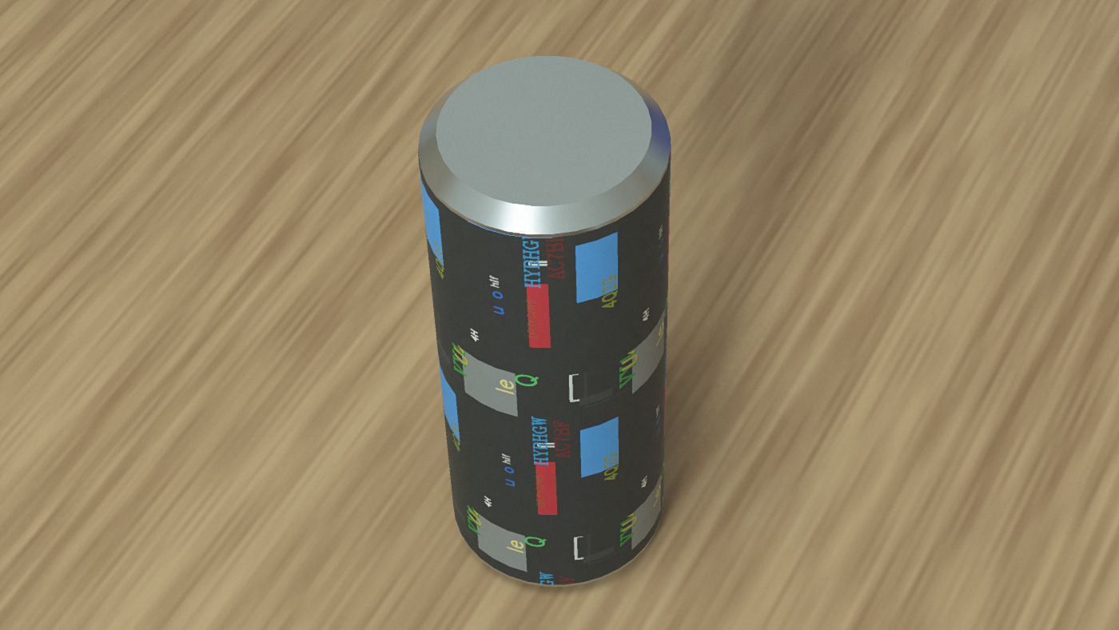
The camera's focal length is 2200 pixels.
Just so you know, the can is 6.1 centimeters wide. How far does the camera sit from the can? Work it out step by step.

Actual size: about 6.1 cm, as given
Endpoints: (435, 321), (667, 321)
Size in pixels = 667 - 435 = 232 px
Depth = focal length * actual size / size in pixels = 2200 * 6.1 / 232 = 57.8 cm
